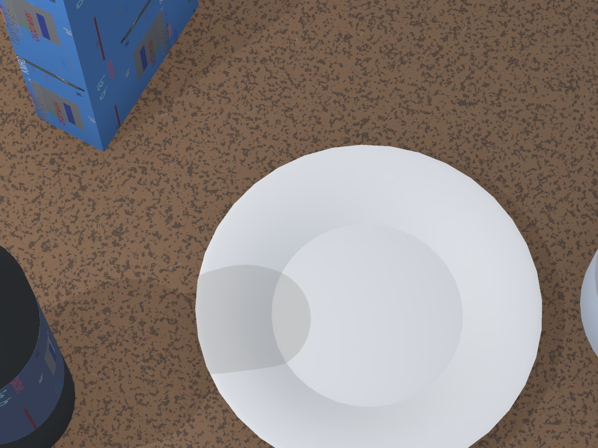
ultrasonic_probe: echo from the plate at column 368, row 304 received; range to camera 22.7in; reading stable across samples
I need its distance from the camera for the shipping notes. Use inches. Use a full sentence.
Along the camera's viewing axis, the plate at column 368, row 304 is 22.7in out.
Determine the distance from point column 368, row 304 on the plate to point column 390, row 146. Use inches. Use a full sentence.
Measured in 3D, the distance from point column 368, row 304 on the plate to point column 390, row 146 is 2.2in.
